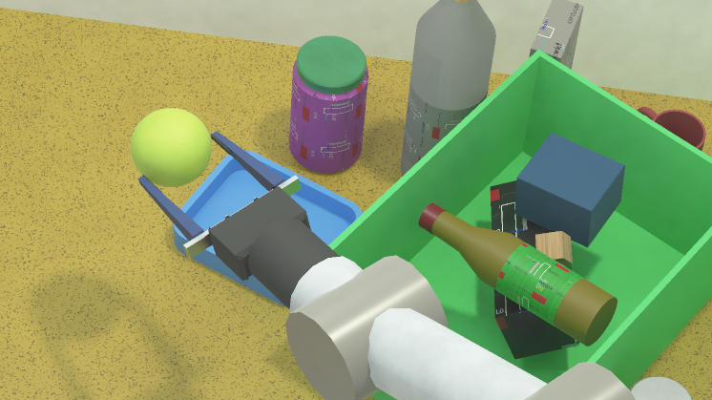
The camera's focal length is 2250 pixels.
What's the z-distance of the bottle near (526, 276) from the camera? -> 2.36 m
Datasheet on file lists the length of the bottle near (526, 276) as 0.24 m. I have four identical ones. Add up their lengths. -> 0.96 m
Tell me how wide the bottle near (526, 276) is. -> 0.06 m
